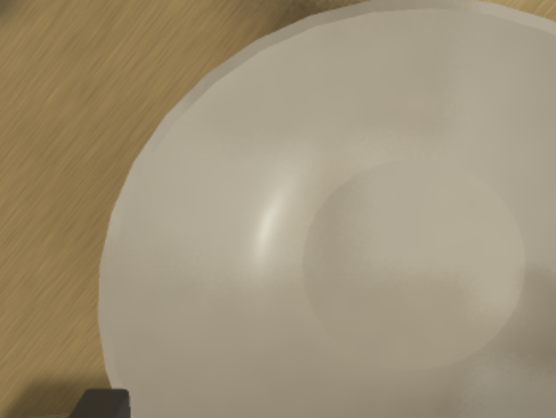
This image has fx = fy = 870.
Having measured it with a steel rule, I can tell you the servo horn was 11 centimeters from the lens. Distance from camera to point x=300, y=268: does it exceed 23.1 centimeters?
Yes.
